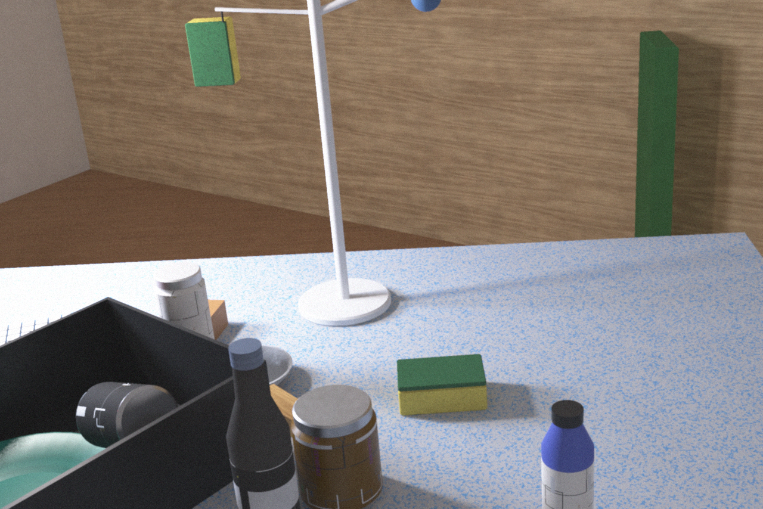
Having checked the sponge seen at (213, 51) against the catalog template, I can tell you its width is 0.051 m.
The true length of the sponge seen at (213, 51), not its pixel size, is 0.074 m.
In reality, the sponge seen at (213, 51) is 0.051 m wide.
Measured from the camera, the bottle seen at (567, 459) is 0.764 m away.
